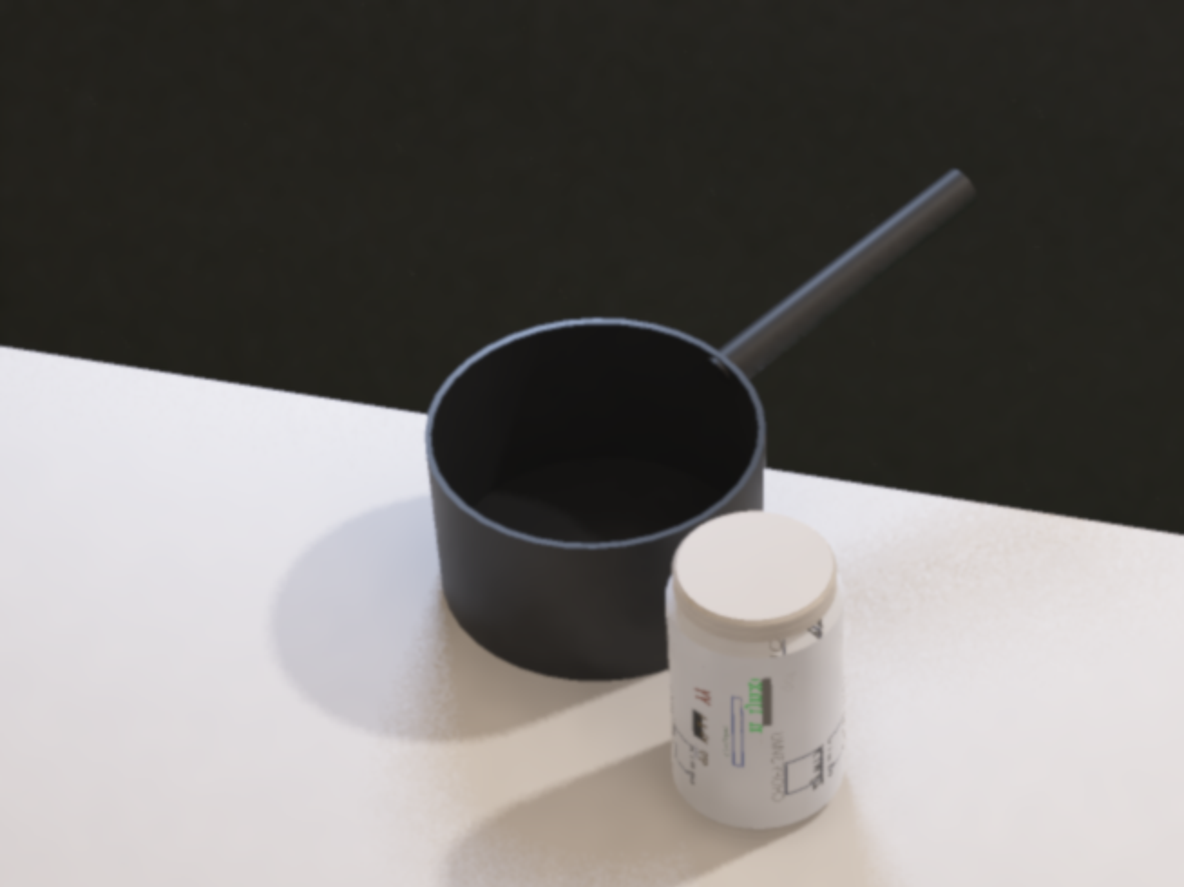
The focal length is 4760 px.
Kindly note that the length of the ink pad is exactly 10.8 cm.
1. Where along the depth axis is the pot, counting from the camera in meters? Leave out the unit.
2.49
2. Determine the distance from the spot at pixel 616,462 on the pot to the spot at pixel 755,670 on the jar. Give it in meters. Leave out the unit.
0.3
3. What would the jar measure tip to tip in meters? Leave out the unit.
0.16
